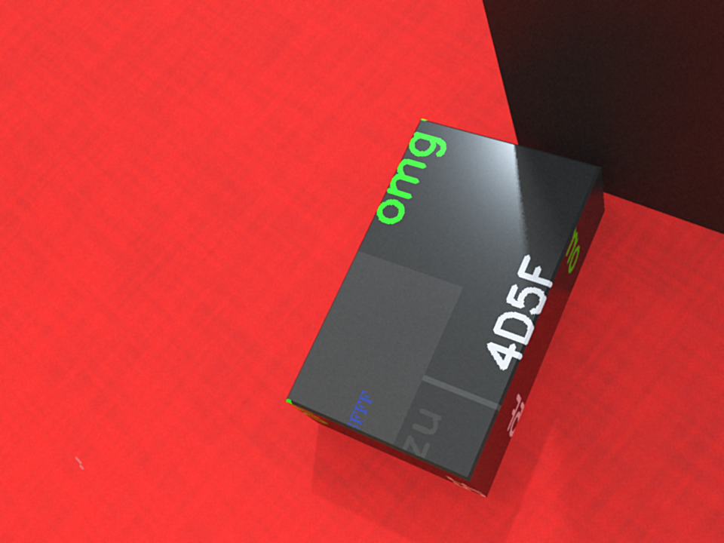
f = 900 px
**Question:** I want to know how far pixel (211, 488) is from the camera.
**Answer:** Approximately 281 millimetres.

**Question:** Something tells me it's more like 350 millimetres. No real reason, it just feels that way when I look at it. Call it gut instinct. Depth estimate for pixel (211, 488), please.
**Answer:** 281 millimetres from the camera.

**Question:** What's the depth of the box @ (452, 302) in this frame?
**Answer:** 248 millimetres, roughly.

